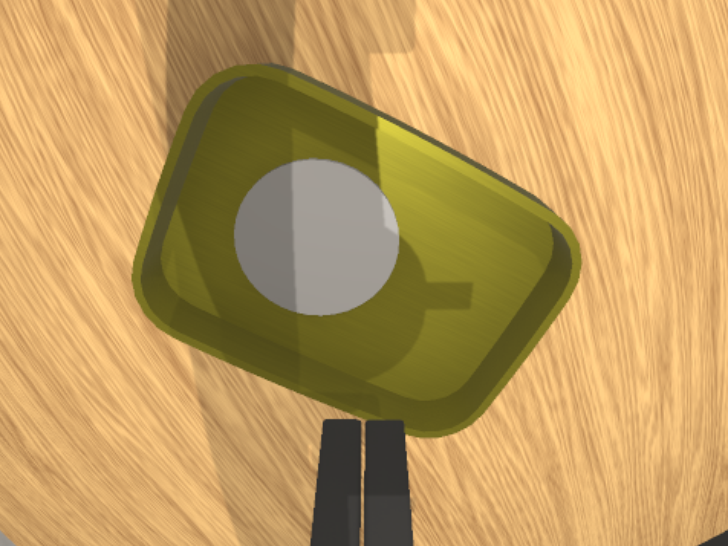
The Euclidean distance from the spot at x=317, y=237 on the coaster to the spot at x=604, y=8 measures 198 millimeters.
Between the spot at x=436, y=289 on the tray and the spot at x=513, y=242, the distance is 50 millimeters.
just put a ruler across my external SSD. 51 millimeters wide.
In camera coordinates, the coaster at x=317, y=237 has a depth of 263 millimeters.
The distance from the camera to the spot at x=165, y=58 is 230 millimeters.
